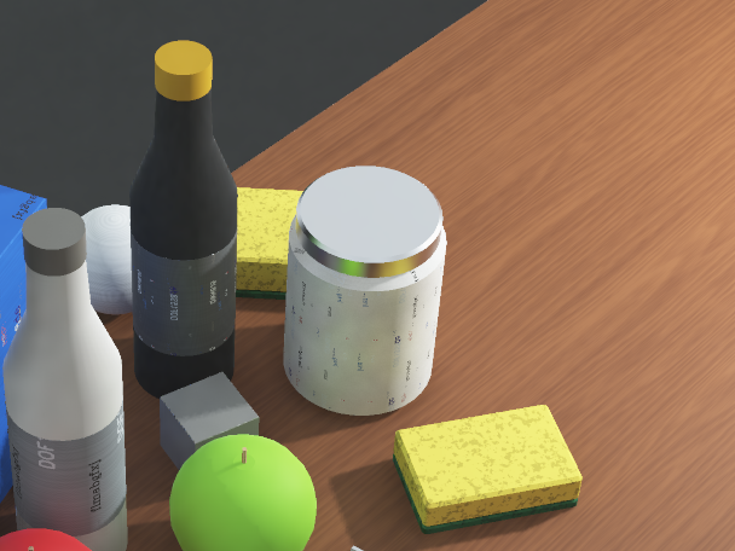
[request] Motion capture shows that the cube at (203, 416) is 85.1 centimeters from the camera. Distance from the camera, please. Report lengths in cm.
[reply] 85.1 centimeters
